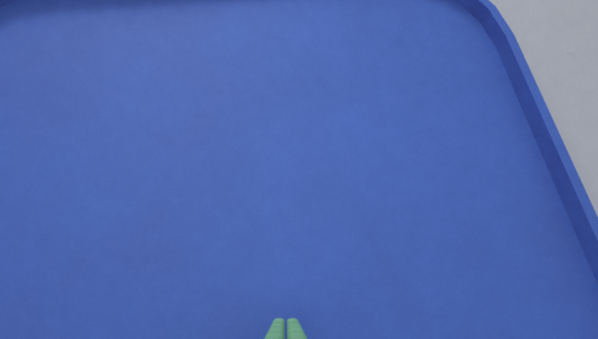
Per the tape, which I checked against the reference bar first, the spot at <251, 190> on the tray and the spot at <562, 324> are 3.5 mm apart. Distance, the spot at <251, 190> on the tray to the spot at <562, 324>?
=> About 117 mm, going by the photo. Is 3.5 mm a typo?
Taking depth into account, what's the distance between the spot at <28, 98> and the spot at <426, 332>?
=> 173 mm
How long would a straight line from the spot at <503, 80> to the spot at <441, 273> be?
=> 94 mm
